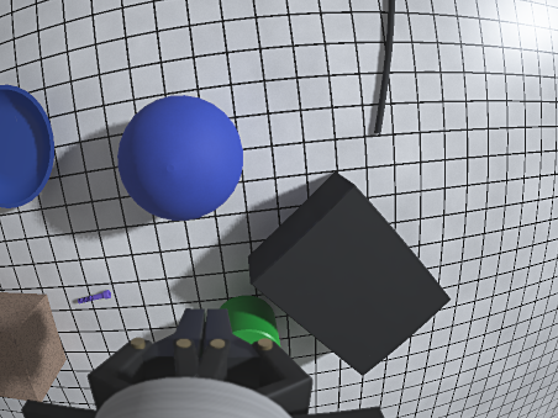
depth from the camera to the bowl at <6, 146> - 20 cm
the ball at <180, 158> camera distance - 16 cm
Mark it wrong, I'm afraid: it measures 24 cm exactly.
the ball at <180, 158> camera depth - 24 cm
